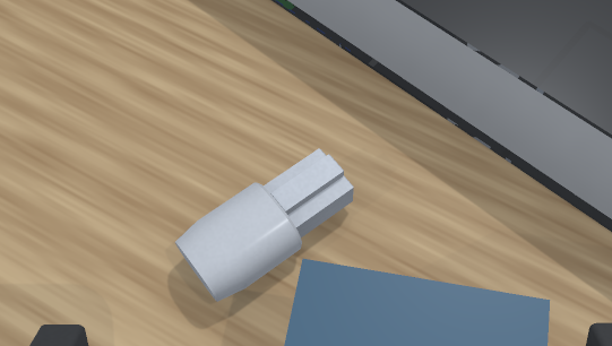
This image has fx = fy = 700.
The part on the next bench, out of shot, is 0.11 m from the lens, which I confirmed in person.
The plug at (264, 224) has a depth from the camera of 0.14 m.
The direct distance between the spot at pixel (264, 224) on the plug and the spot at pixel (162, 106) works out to 0.05 m.
